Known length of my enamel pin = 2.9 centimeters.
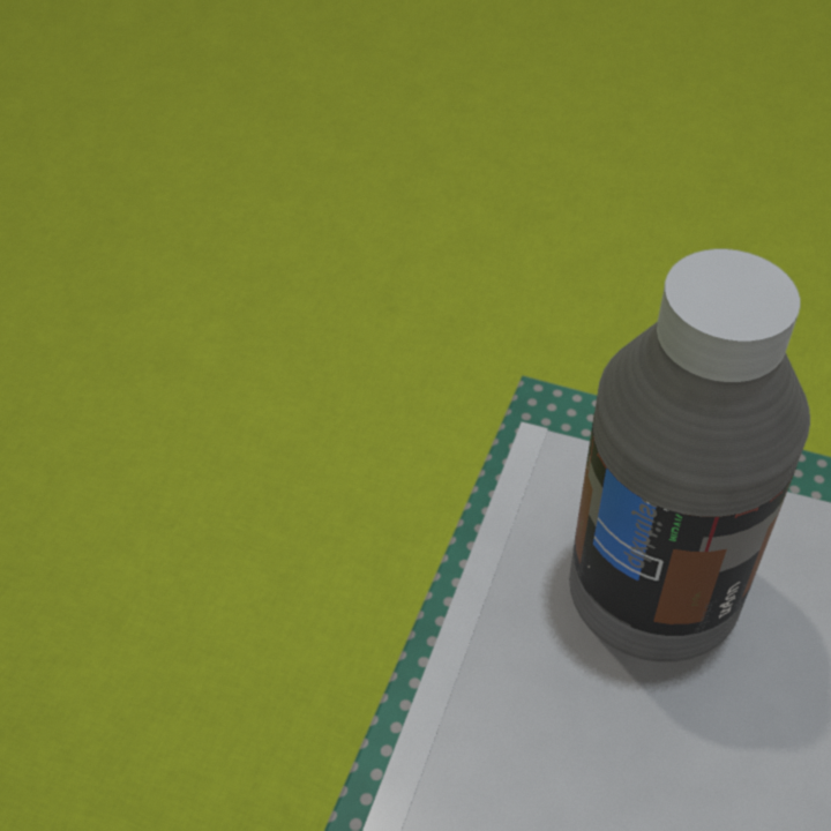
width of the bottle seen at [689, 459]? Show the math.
Distance from the camera ≈ 27.3 cm
Edges: (594, 419), (786, 490)
Size in the image = √((786 − 594)² + (490 − 419)²) = 205 px
Focal length ≈ 1120 px
Physical size = distance from the camera × size in the image / focal length = 27.3 × 205 / 1120 = 5.0 cm
